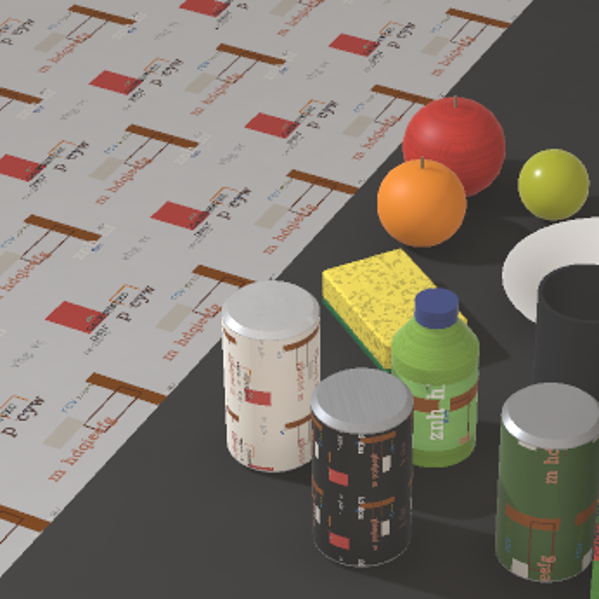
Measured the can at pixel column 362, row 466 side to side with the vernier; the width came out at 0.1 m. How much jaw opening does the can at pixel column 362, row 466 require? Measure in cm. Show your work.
Physical span ≈ 10.0 cm (given)
Answer: 10.0 cm
